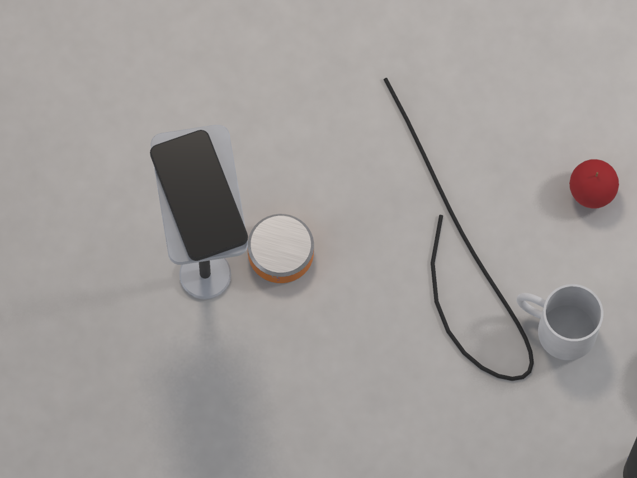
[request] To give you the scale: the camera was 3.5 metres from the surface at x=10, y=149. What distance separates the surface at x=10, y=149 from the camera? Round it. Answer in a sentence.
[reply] The depth at the surface at x=10, y=149 is 3.5 metres.
